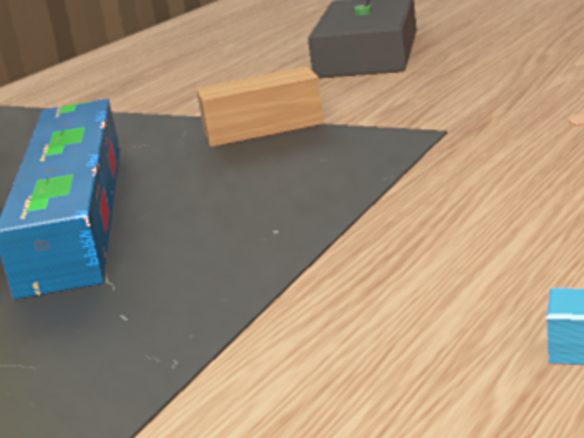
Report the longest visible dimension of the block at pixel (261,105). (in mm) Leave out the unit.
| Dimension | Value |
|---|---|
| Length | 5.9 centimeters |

59

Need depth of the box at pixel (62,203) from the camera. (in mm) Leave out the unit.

361

